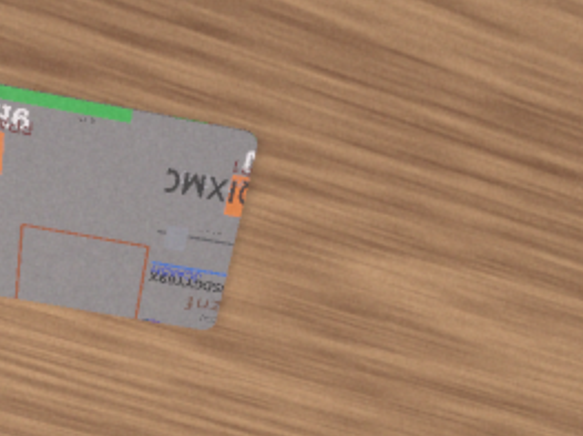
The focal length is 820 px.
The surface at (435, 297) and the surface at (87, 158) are 9 centimeters apart.
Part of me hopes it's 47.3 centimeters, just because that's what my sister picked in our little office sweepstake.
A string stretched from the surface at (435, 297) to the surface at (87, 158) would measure 9 centimeters.
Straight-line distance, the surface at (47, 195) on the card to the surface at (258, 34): 6 centimeters.
